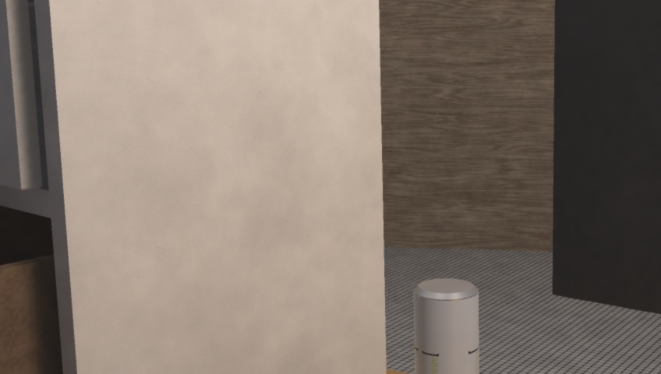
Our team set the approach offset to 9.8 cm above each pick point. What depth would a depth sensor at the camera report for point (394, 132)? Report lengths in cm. 411.9cm
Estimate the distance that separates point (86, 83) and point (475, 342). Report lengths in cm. 44.9cm
